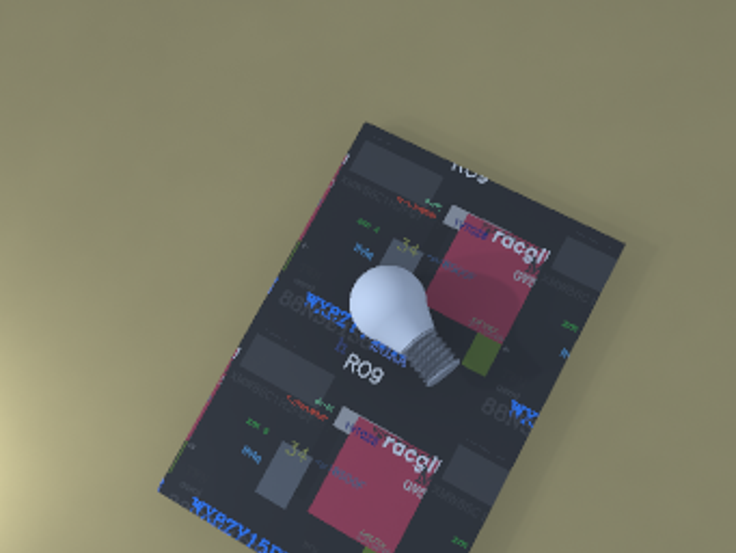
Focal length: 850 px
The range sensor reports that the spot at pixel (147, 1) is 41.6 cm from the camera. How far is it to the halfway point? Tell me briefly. That would be 20.8 cm.
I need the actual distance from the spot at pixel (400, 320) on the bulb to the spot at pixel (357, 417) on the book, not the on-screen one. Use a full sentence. The 3D distance between the spot at pixel (400, 320) on the bulb and the spot at pixel (357, 417) on the book comes to 4.9 cm.
